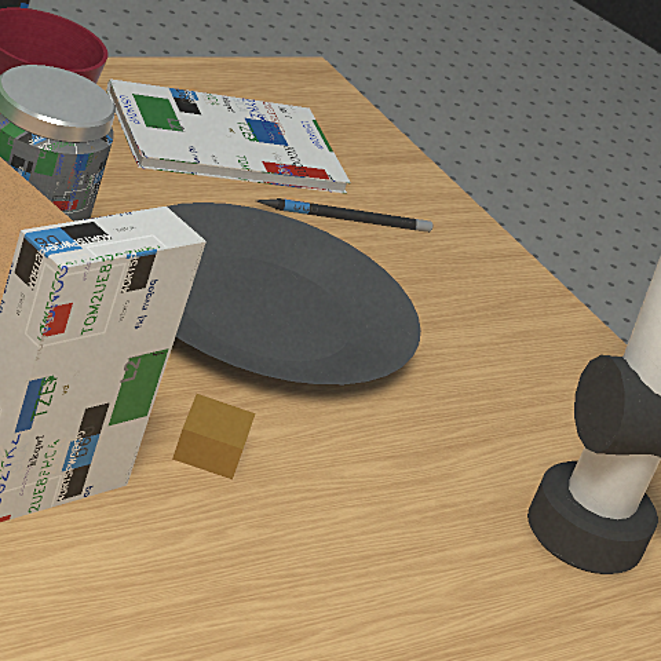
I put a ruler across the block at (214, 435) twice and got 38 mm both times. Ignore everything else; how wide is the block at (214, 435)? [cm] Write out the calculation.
Physical size = 3.8 cm (as stated)
There's nothing to calculate: the width is 3.8 cm.
